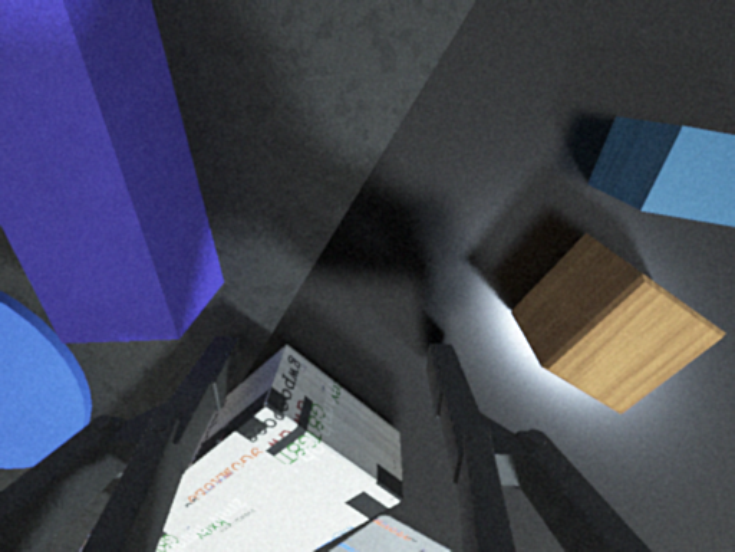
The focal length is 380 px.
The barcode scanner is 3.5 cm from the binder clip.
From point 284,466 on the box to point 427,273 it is 7.9 cm.
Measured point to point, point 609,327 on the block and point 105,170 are 12.5 cm apart.
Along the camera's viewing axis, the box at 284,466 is 12.6 cm out.
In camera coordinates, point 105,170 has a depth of 8.2 cm.
